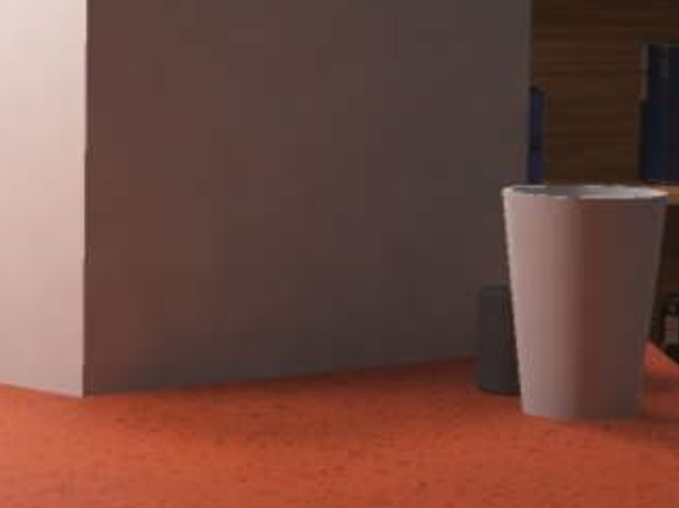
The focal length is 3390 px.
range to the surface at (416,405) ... 1.36 m.
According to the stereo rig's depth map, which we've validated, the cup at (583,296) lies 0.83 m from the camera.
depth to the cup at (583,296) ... 0.83 m.
